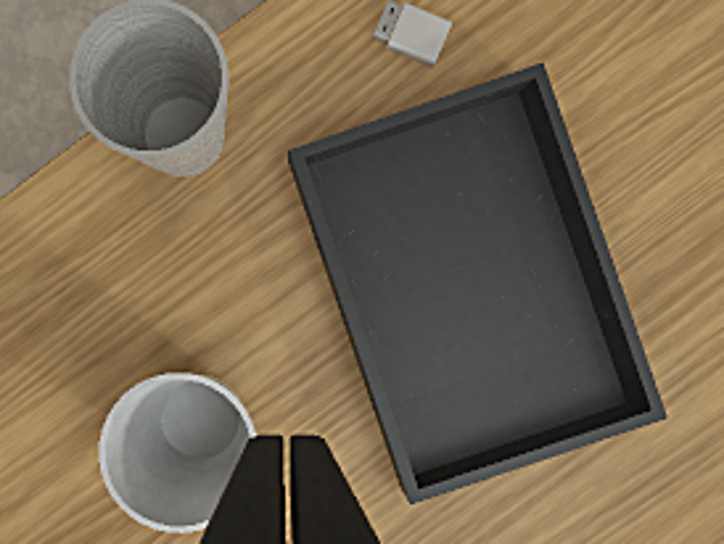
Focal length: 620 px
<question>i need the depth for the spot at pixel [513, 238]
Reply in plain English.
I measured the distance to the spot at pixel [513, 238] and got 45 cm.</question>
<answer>The stated value is 45 cm.</answer>
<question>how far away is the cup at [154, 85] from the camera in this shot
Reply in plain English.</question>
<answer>That's 39.3 cm.</answer>
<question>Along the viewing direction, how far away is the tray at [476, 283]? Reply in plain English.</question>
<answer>44.5 cm from the camera.</answer>
